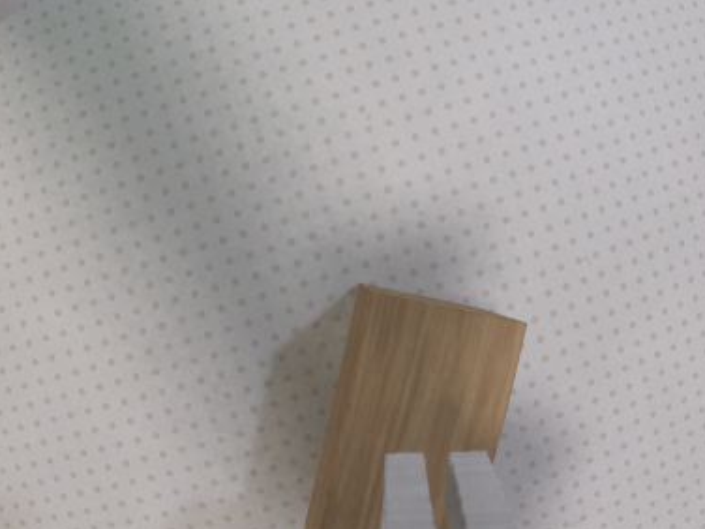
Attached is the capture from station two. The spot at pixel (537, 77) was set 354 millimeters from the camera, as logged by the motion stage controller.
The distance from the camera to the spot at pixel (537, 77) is 354 millimeters.
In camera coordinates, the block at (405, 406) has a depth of 259 millimeters.
